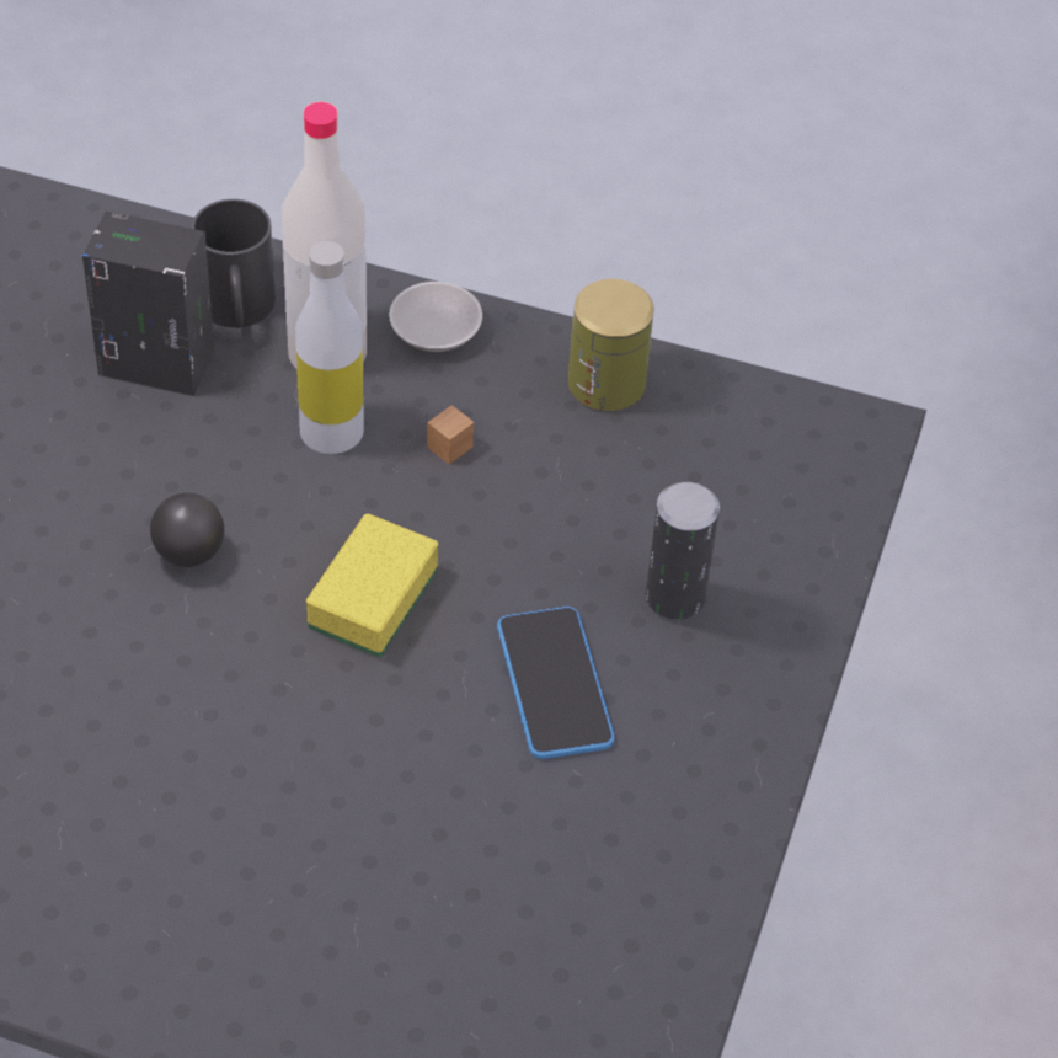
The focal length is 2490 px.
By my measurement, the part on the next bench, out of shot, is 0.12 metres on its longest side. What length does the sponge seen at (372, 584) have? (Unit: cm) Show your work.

Distance ≈ 219.1 cm
Endpoints: (337, 638), (407, 530)
Apparent size = √((407 − 337)² + (638 − 530)²) = 129 px
Physical size = distance × apparent size / focal length = 219.1 × 129 / 2490 = 11.4 cm
